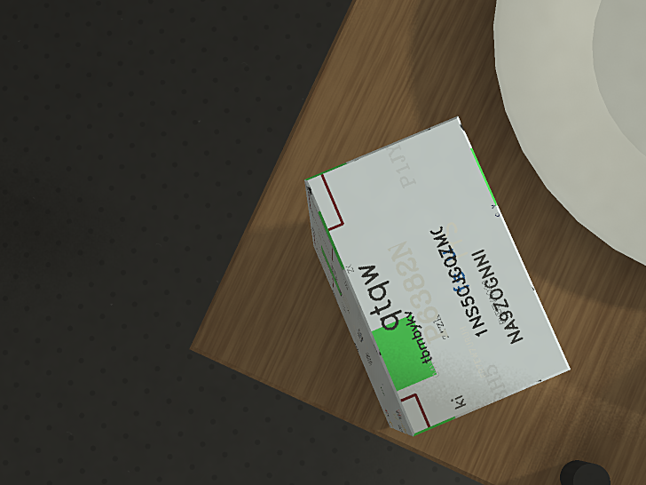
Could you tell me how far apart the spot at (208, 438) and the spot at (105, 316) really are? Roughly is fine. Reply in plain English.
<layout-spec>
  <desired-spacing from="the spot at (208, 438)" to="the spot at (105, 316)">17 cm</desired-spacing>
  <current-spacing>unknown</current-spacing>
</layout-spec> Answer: Just about 18 cm.
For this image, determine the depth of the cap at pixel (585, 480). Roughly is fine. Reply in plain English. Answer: Roughly 51 cm.
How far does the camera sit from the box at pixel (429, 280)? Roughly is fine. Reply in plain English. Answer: Roughly 39 cm.
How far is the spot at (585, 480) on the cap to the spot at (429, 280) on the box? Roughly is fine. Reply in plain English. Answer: Around 17 cm, point to point.
